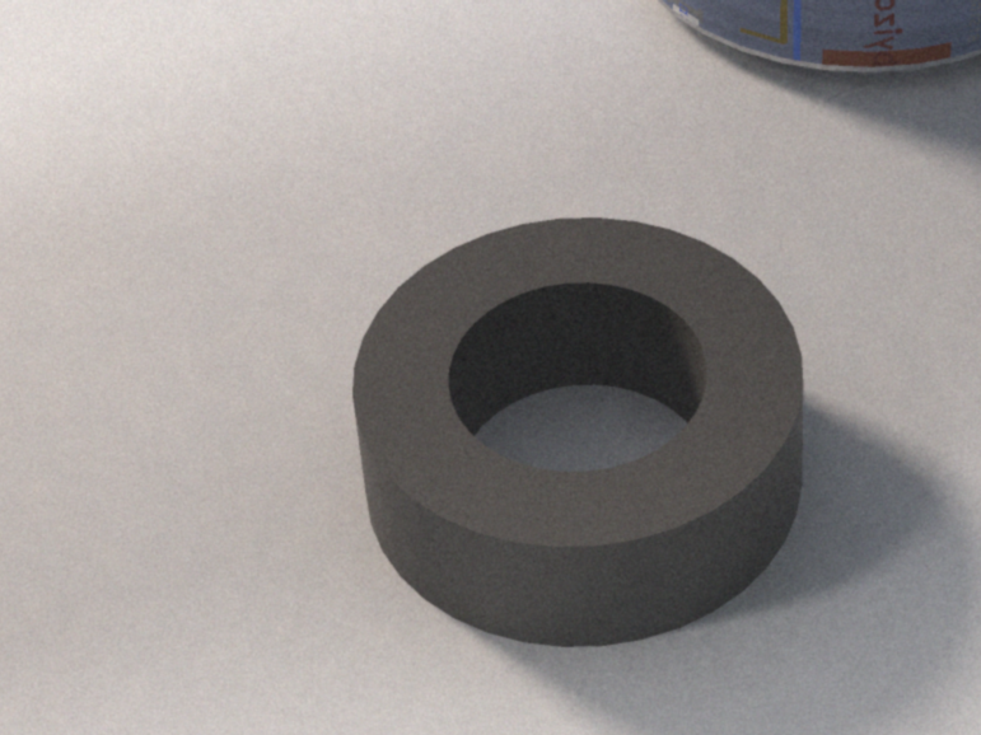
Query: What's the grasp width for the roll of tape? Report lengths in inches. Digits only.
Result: 2.1
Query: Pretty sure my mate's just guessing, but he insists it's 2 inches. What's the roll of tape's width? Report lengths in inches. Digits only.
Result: 2.1
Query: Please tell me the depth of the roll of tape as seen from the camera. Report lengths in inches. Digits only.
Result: 15.4
